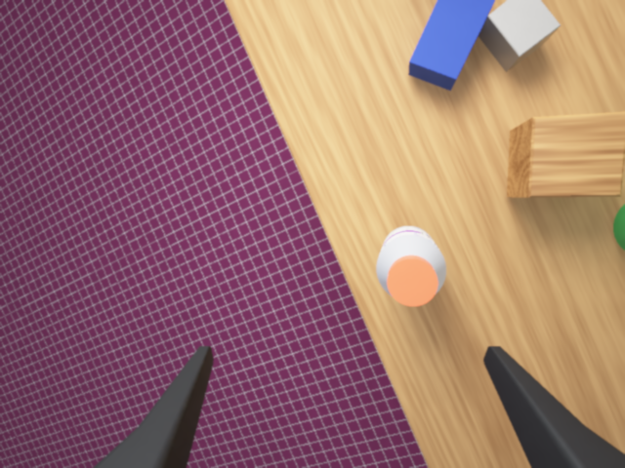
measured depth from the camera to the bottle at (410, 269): 212mm.
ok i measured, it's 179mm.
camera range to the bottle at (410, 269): 179mm.
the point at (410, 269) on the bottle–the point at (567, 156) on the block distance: 121mm.
